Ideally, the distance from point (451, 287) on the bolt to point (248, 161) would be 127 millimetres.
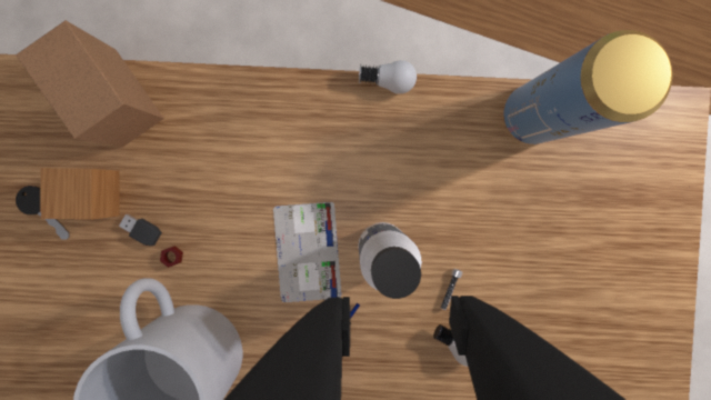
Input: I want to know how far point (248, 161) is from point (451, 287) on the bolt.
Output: ~210 millimetres
